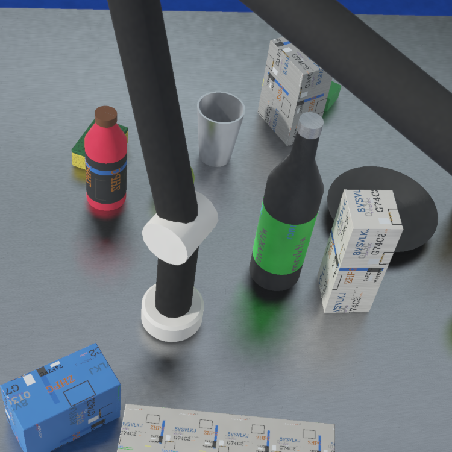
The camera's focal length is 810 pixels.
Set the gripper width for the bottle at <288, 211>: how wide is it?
The span of the bottle at <288, 211> from edge to edge is 0.073 metres.
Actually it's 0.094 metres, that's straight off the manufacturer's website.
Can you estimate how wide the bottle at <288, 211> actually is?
The true width of the bottle at <288, 211> is 0.094 metres.
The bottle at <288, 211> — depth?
The camera sees the bottle at <288, 211> at a depth of 1.342 metres.
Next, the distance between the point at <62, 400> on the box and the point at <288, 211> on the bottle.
From the point at <62, 400> on the box to the point at <288, 211> on the bottle it is 0.457 metres.
